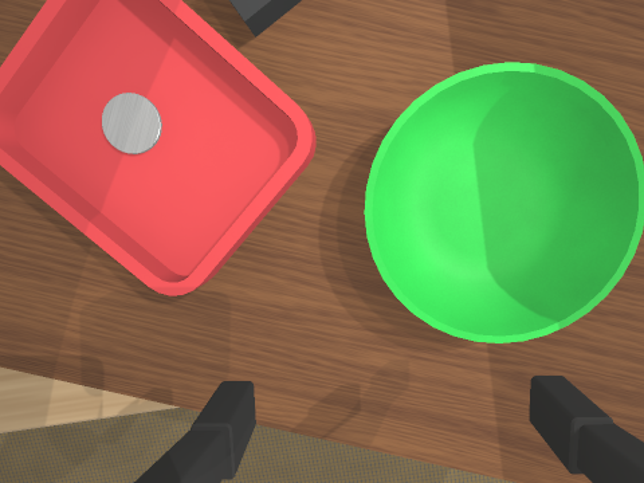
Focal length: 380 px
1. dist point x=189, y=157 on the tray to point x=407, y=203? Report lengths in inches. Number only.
3.9
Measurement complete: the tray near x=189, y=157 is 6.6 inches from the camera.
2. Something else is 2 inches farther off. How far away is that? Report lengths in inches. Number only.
8.6
